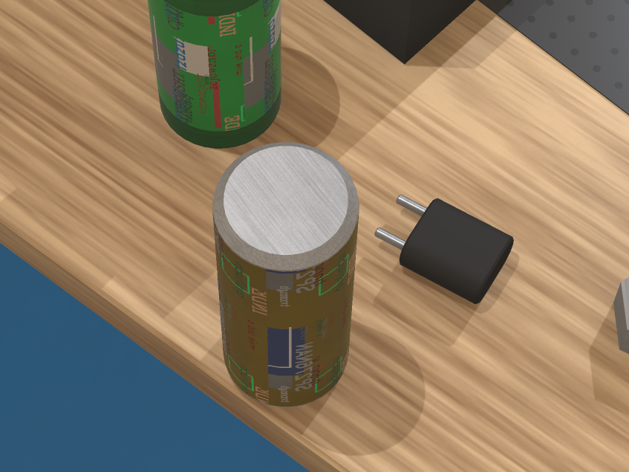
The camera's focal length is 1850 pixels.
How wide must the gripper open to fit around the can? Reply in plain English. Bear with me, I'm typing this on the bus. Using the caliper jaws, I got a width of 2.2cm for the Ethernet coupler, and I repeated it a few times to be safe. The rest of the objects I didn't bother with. 5.1cm
